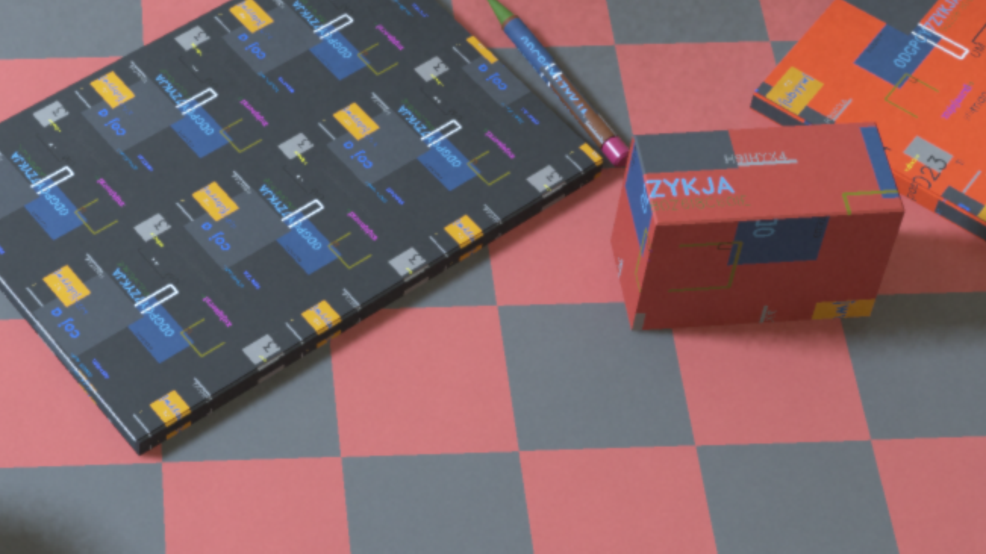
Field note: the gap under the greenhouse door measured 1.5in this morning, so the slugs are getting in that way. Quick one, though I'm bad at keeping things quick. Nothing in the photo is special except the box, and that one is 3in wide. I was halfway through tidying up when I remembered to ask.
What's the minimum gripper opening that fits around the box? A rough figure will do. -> 3in
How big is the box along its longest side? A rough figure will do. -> about 4in
